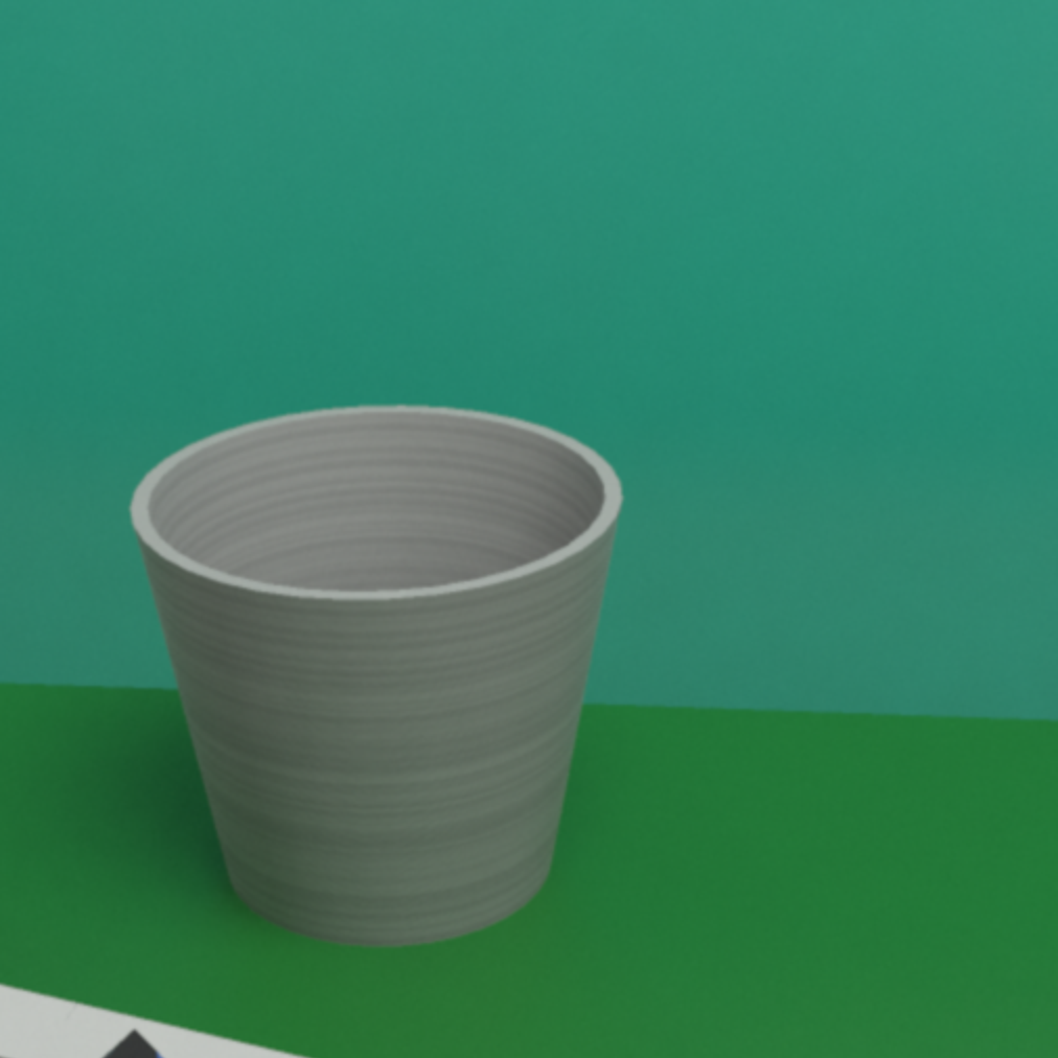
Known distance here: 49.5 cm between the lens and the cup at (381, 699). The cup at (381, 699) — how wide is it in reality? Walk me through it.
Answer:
Depth = 49.5 cm, as given
Edges: (176, 676), (586, 676)
Apparent size = 586 − 176 = 410 px
Focal length ≈ 2750 px
Actual size = depth × apparent size / focal length = 49.5 × 410 / 2750 = 7.4 cm
